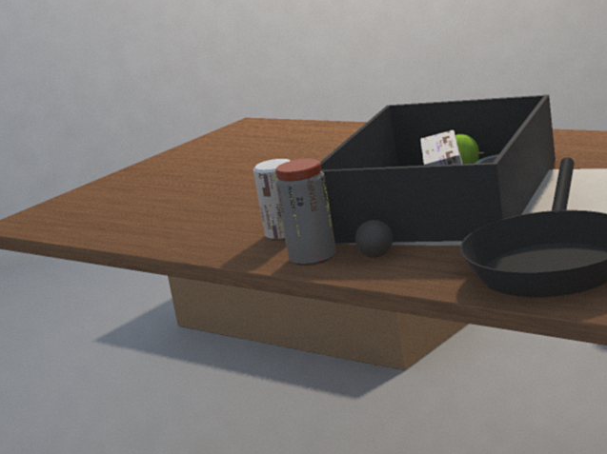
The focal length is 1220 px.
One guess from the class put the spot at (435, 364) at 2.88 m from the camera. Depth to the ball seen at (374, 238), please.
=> 1.81 m.
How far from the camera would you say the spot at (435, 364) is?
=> 3.12 m.
